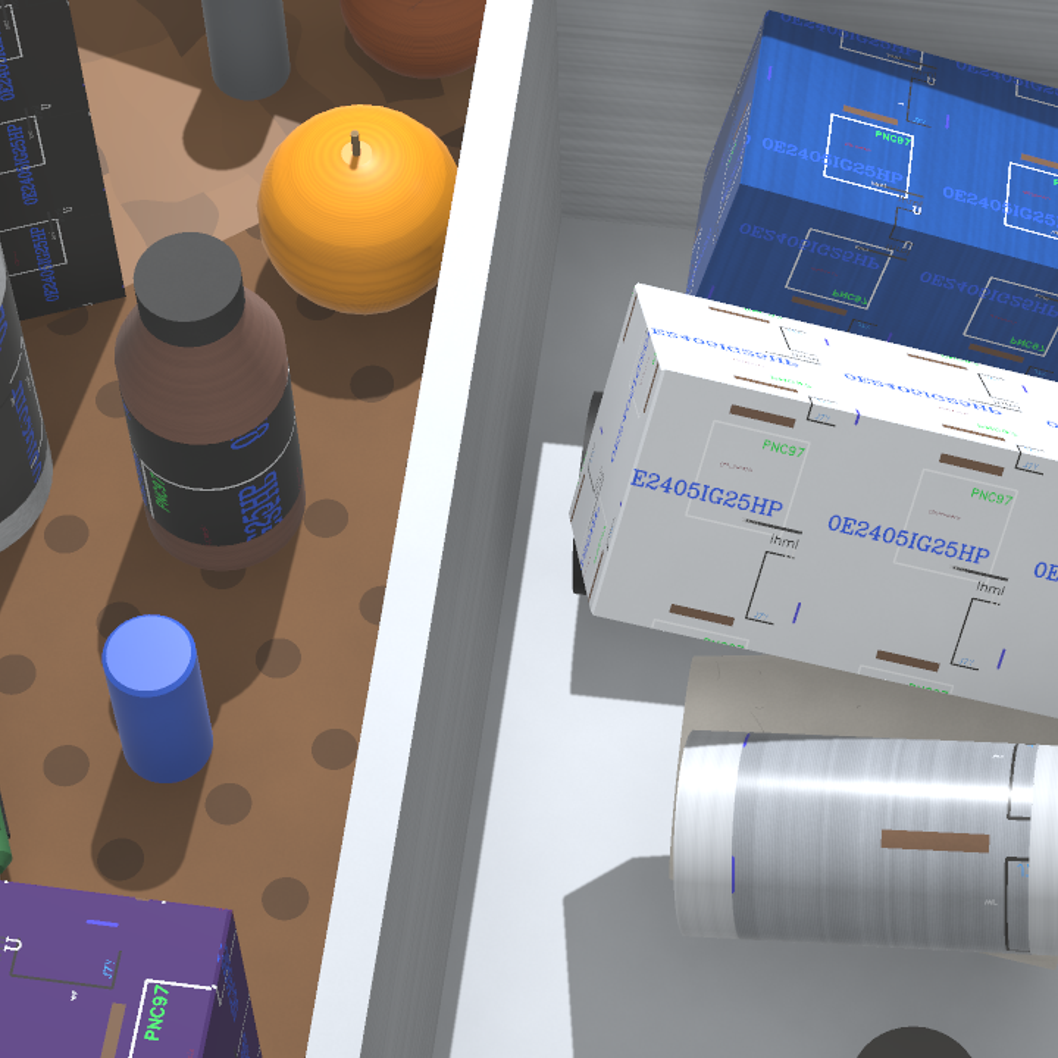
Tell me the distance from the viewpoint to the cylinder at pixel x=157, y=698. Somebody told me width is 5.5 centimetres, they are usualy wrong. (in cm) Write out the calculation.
Real size ≈ 2.6 cm
Endpoints: (114, 707), (203, 689)
Size in the image = √((203 − 114)² + (707 − 689)²) = 91 px
Focal length ≈ 3980 px
Depth = focal length × real size / size in the image = 3980 × 2.6 / 91 = 113.7 cm
